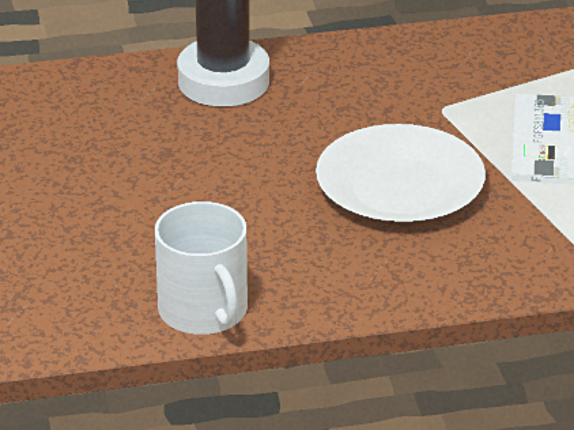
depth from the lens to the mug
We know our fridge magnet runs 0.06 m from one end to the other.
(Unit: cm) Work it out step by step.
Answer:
True size ≈ 13.3 cm
Edges: (199, 201), (203, 333)
Size in pixels = √((203 - 199)² + (333 - 201)²) = 132 px
Focal length ≈ 2470 px
Depth = focal length × true size / size in pixels = 2470 × 13.3 / 132 = 248.9 cm
